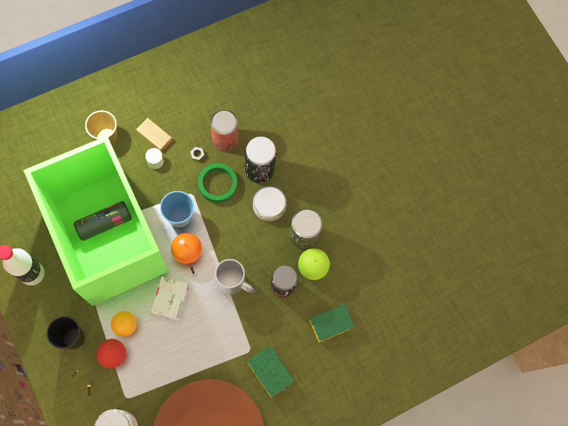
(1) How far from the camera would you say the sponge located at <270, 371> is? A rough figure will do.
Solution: It's 1.8 m away.
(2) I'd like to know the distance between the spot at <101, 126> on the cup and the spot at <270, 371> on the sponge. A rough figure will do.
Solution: About 0.8 m apart.
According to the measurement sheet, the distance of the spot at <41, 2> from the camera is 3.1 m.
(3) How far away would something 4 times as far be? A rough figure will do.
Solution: That would be 12.4 m.
